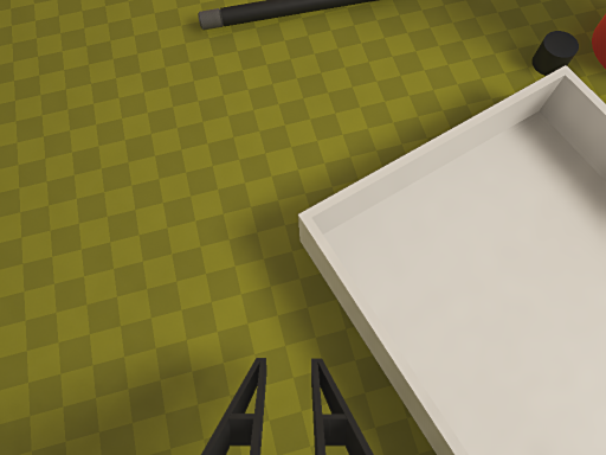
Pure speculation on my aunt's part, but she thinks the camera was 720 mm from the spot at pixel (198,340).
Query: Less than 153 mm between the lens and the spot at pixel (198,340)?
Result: no
